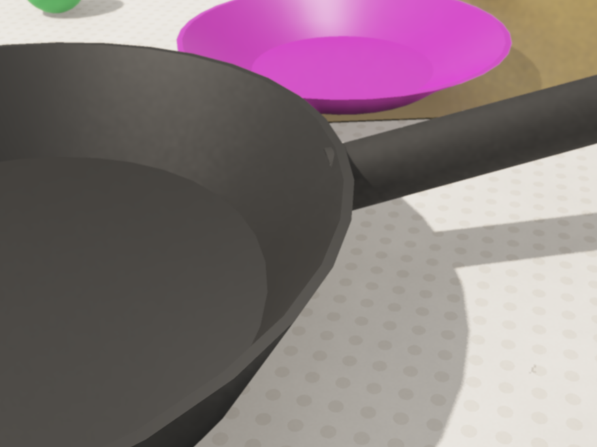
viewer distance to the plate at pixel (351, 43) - 16.4 inches.
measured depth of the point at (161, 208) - 10.8 inches.
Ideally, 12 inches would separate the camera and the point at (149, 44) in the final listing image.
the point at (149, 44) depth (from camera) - 17.1 inches.
